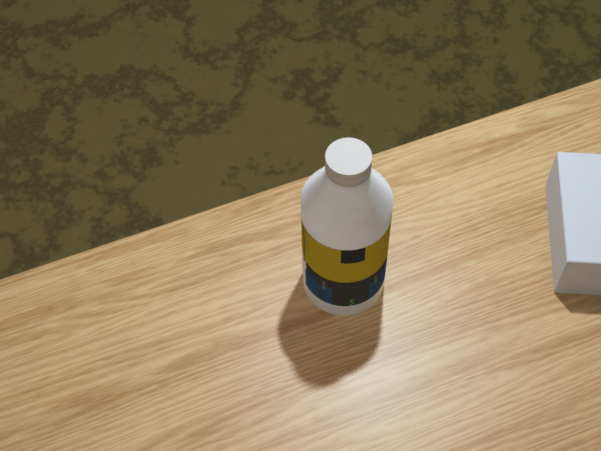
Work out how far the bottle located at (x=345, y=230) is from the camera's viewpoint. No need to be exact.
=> 62 cm
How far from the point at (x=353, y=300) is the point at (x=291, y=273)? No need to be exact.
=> 6 cm
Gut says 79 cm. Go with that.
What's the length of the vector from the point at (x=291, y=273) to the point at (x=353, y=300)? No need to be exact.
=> 6 cm
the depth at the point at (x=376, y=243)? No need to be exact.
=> 64 cm
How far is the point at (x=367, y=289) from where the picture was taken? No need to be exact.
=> 69 cm
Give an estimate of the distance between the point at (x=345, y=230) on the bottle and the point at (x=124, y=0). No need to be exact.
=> 160 cm
